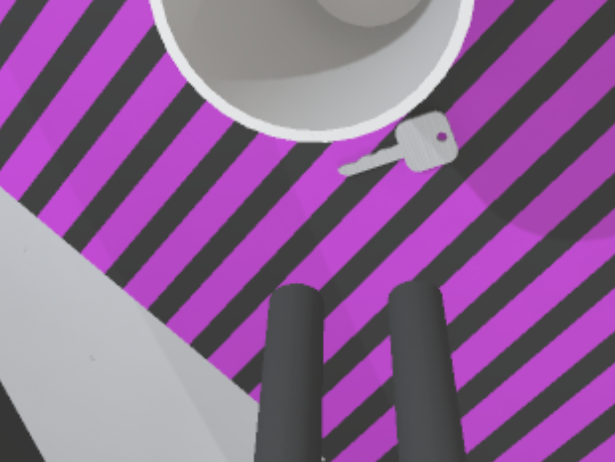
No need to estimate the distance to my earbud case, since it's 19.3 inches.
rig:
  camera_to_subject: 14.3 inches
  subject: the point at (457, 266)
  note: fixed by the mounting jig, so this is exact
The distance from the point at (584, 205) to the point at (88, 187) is 9.4 inches.
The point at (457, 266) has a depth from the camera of 14.3 inches.
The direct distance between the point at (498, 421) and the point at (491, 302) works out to 2.6 inches.
